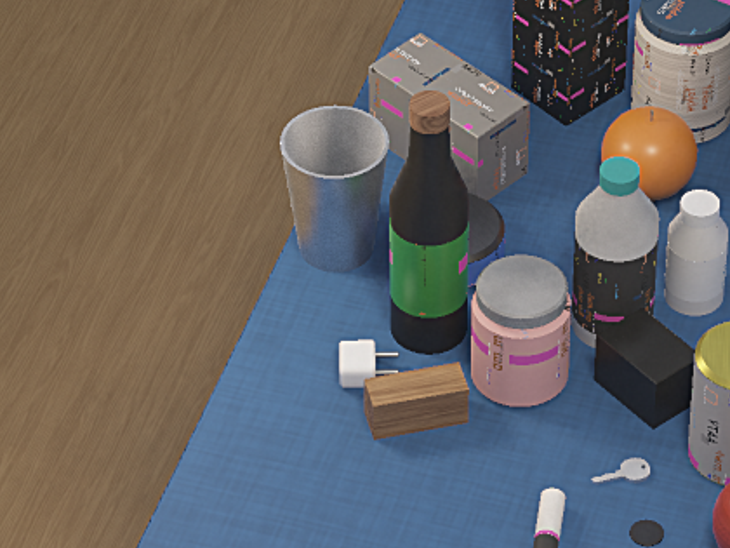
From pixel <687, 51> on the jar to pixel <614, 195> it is 0.23 m.
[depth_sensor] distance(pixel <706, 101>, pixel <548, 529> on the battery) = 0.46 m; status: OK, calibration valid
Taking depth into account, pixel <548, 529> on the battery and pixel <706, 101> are 0.46 m apart.
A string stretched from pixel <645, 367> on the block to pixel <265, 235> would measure 1.5 m.
